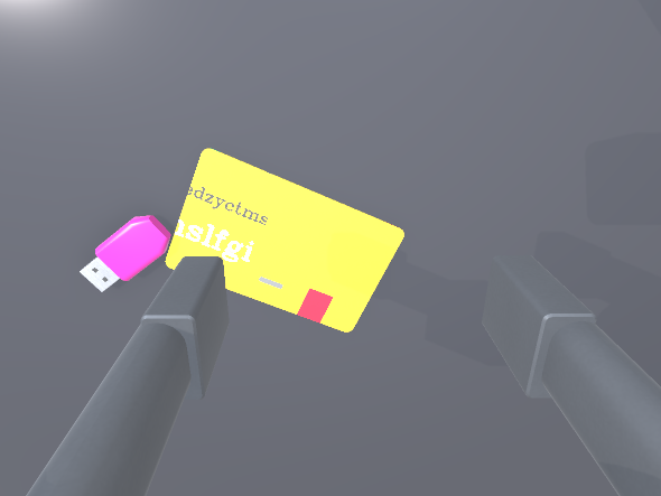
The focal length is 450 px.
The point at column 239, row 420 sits 220 millimeters from the camera.
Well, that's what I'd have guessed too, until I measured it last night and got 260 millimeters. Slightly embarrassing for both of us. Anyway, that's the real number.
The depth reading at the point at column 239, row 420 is 260 millimeters.
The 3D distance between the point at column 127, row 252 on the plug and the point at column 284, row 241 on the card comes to 73 millimeters.
